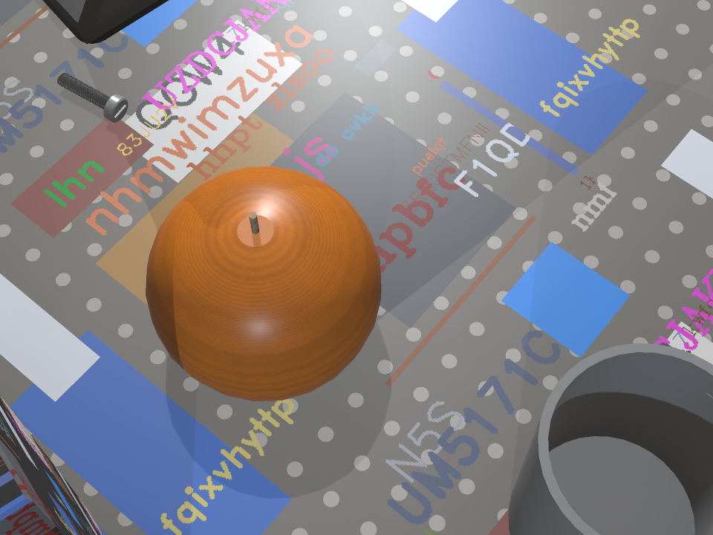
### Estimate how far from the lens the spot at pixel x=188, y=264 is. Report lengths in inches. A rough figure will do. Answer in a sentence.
The camera is separated from the spot at pixel x=188, y=264 by 15 in.

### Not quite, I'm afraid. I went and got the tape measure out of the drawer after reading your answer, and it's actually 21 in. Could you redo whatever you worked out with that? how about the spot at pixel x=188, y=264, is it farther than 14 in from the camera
yes

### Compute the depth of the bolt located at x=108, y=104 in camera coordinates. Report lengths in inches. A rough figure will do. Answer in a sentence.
Relative to the camera, the bolt located at x=108, y=104 sits at a depth of 27 in.

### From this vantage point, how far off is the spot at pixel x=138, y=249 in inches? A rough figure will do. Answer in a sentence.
Along the camera's viewing axis, the spot at pixel x=138, y=249 is 26 in out.

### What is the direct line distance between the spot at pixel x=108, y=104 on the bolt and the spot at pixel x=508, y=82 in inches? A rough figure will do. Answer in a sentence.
A string stretched from the spot at pixel x=108, y=104 on the bolt to the spot at pixel x=508, y=82 would measure 9 in.

